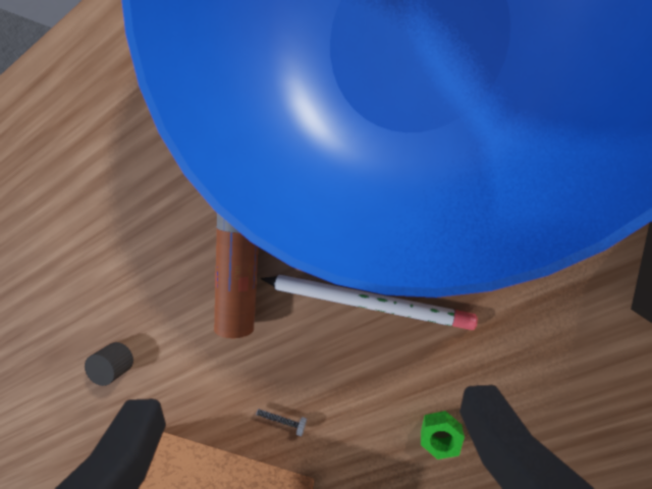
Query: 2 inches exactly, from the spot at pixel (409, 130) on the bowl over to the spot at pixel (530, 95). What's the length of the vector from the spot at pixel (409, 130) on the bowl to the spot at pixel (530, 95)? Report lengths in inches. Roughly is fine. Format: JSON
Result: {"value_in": 2}
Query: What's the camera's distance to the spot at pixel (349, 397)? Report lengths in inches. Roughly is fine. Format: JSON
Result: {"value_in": 9}
